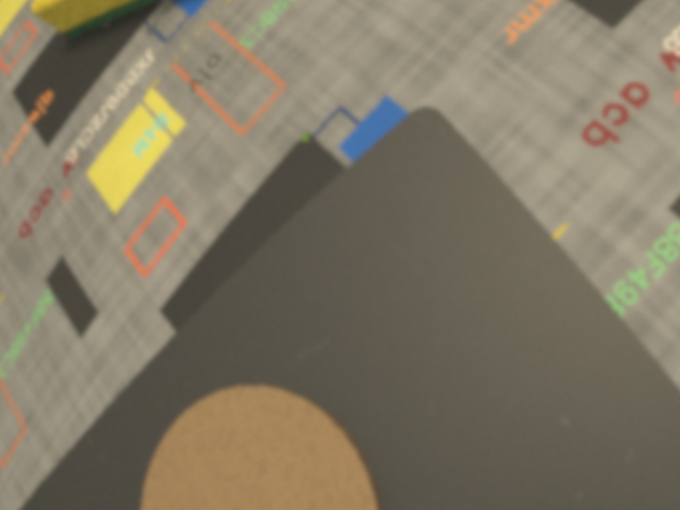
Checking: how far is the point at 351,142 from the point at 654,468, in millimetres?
152 mm
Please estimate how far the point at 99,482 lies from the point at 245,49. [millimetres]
185 mm
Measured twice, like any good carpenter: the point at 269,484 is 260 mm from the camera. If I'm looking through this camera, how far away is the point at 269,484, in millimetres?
260 mm
